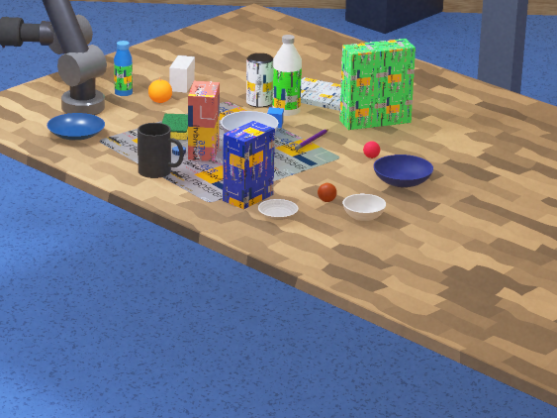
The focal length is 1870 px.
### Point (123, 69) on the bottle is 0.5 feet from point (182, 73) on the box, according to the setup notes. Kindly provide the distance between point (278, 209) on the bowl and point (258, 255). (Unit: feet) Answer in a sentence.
It comes to 0.7 feet.

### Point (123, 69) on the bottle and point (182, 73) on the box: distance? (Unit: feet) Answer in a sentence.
I'll go with the given 0.5 feet.

